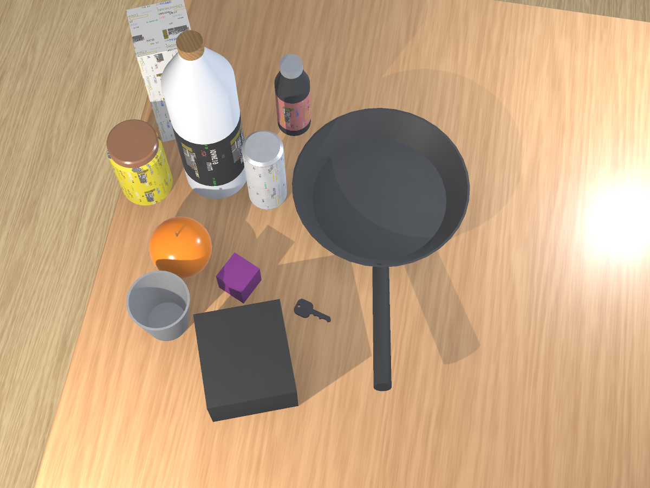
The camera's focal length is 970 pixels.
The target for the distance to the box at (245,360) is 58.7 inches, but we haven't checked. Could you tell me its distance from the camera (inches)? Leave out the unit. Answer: 46.9
